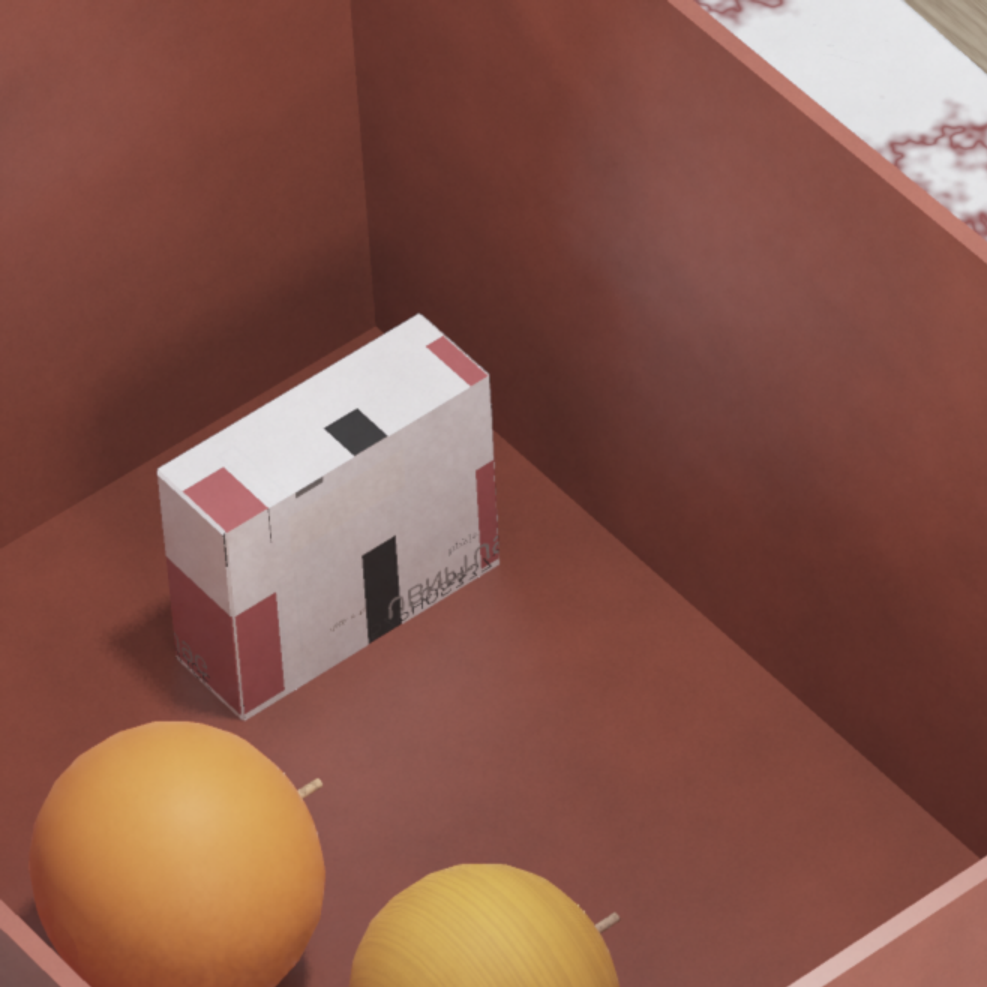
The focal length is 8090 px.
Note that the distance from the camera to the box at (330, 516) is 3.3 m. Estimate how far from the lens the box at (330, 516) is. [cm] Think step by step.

Depth = 330.0 cm, as given
No estimate is needed, so the answer is 330.0 cm.
